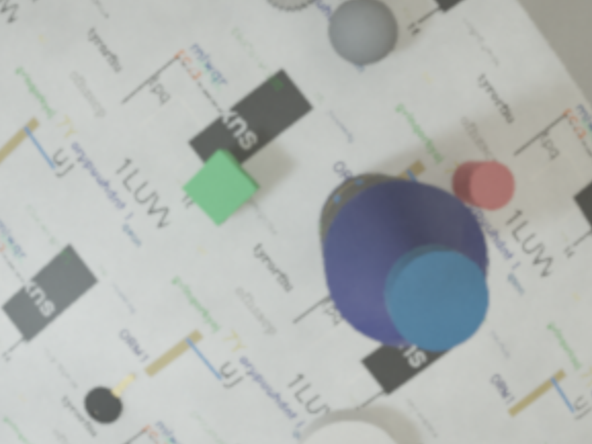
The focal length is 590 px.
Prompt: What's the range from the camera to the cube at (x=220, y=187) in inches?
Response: ~12.5 inches

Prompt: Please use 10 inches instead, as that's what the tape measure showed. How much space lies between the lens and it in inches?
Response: 10 inches

